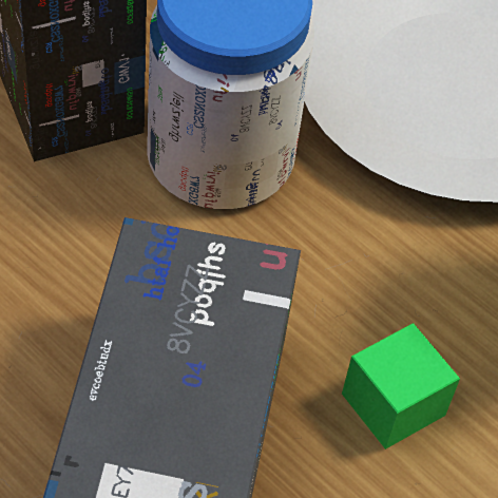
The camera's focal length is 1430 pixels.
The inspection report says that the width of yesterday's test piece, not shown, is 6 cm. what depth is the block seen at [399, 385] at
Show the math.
Actual span ≈ 4.3 cm
Opposite edges: (359, 416), (439, 353)
Span in the image = √((439 − 359)² + (416 − 353)²) = 102 px
Depth = focal length × actual span ÷ span in the image = 1430 × 4.3 ÷ 102 = 60.3 cm
